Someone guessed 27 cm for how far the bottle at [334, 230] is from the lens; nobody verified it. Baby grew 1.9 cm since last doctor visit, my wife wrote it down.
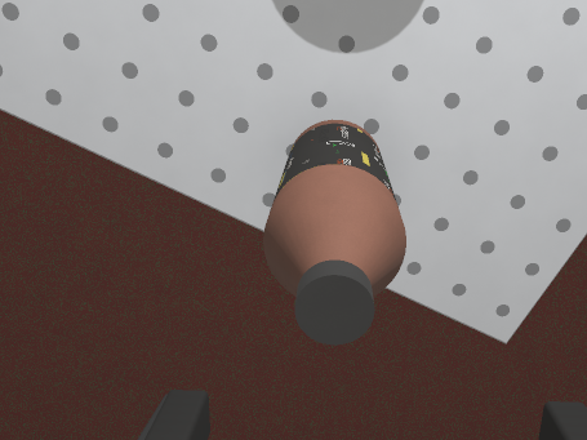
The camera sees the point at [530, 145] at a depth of 37 cm.
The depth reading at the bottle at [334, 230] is 22 cm.
